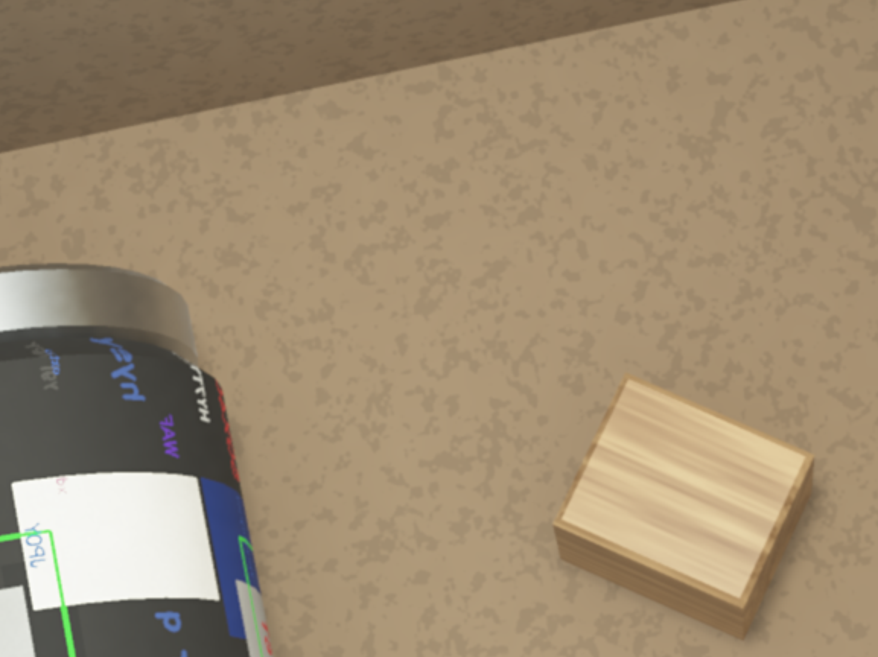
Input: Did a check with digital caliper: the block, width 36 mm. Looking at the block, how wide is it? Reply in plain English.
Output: 36 mm wide.
